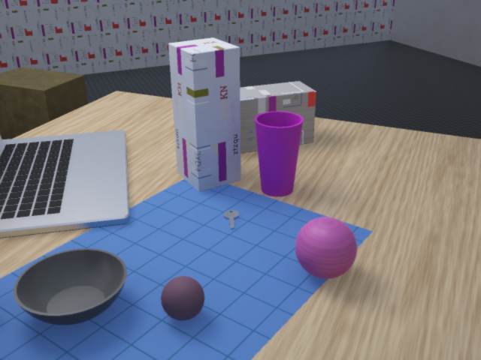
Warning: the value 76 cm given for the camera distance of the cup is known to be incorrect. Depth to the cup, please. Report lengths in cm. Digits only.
71.5

